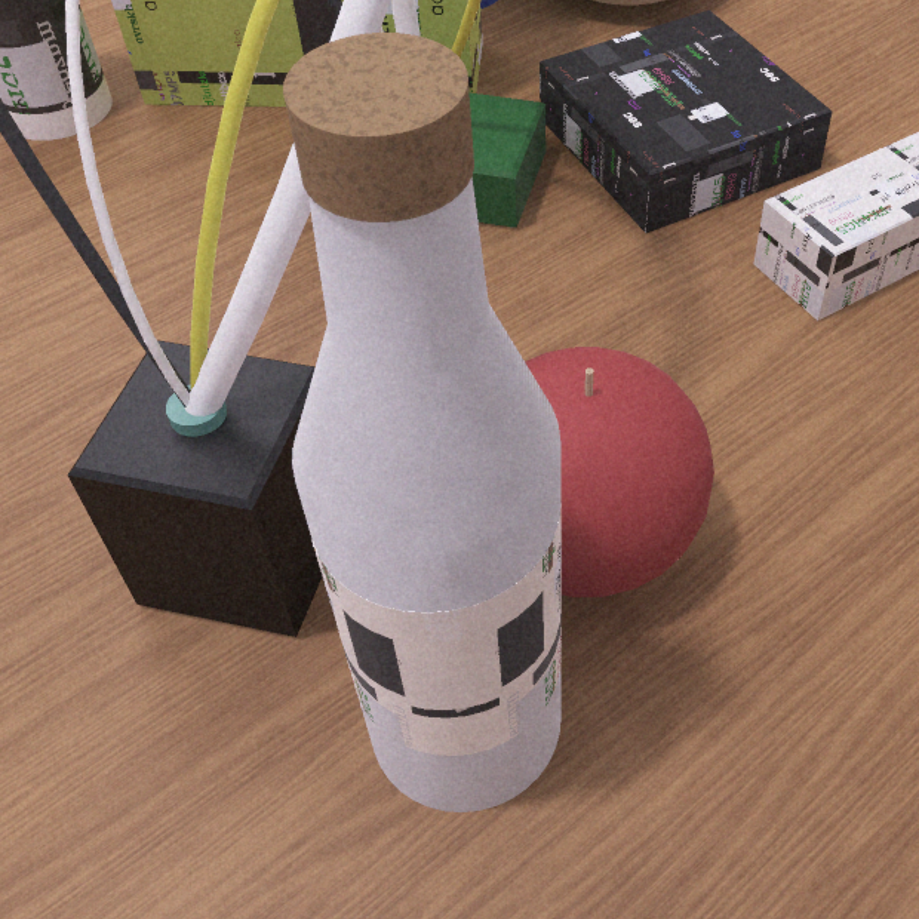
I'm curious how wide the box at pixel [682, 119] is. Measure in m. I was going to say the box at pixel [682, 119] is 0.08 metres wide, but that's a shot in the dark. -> 0.108 m.
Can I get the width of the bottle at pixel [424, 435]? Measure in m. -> 0.055 m.
